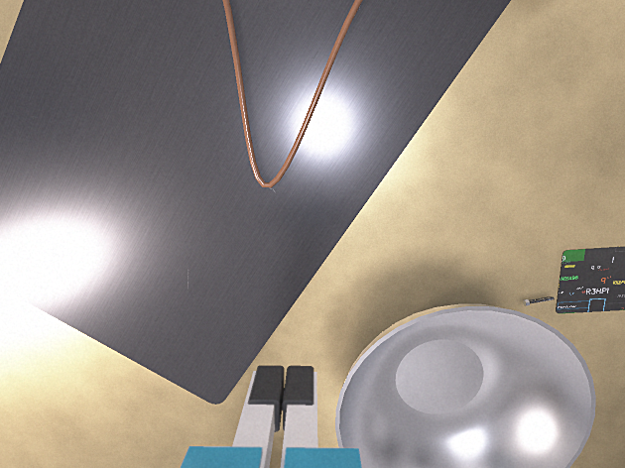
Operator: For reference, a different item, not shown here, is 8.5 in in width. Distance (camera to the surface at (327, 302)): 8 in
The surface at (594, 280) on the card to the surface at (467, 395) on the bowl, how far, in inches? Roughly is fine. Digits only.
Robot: 4
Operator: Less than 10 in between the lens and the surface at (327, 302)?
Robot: yes
